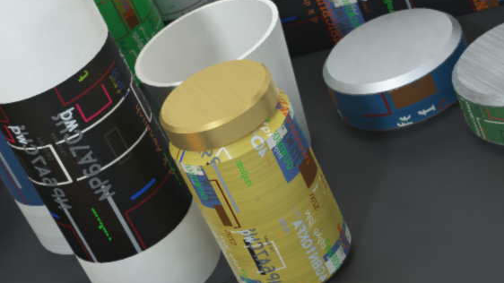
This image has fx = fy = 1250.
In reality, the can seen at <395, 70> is 8.2 centimetres wide.
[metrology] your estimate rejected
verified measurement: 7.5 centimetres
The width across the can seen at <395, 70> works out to 7.5 centimetres.
